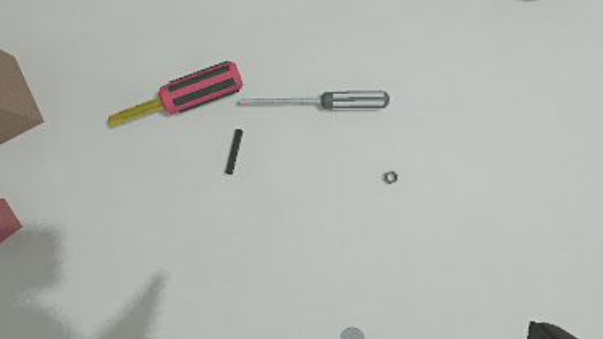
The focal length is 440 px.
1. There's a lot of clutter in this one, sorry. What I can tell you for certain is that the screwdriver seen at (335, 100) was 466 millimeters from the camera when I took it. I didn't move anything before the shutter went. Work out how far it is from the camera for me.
Depth: 466 millimeters.
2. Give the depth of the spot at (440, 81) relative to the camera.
484 millimeters.
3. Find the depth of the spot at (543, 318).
The camera is 464 millimeters from the spot at (543, 318).
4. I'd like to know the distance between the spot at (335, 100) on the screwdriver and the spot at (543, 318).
It comes to 308 millimeters.
